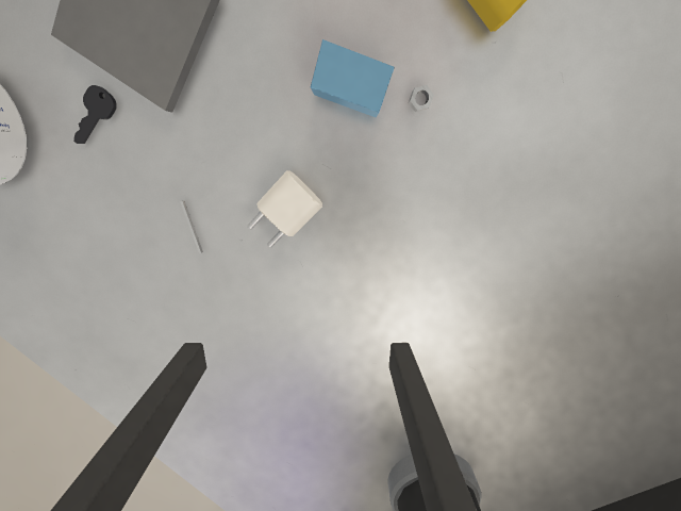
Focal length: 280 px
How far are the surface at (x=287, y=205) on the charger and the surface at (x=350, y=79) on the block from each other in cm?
8

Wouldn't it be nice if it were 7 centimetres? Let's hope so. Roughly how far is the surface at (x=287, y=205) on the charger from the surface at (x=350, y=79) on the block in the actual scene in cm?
8

